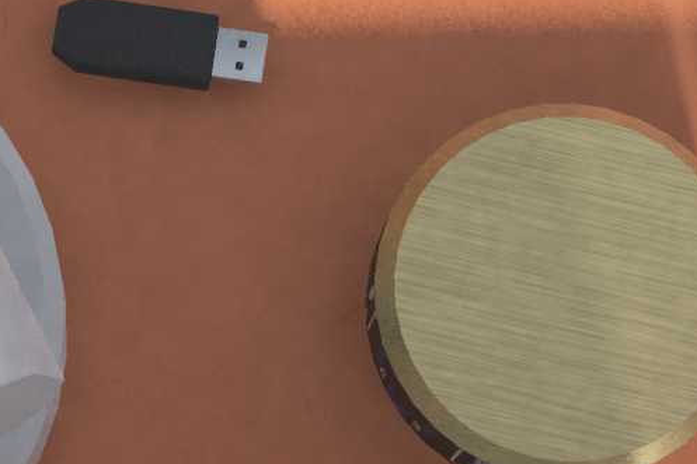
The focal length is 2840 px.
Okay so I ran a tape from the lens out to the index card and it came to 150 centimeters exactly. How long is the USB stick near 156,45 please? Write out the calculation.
Distance from the camera ~ 65.9 cm
Edge pixels: (54, 30), (264, 60)
Size in the image = sqrt((264 - 54)**2 + (60 - 30)**2) = 212 px
Physical size = distance from the camera * size in the image / focal length = 65.9 * 212 / 2840 = 4.9 cm
